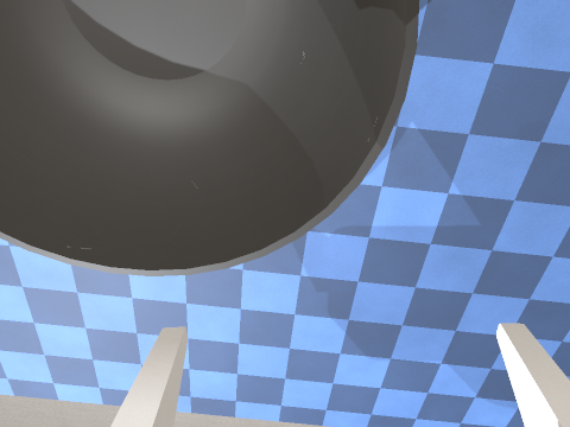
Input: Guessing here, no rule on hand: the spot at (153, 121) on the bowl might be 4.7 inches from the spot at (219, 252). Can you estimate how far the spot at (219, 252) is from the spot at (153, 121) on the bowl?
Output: 2.5 inches
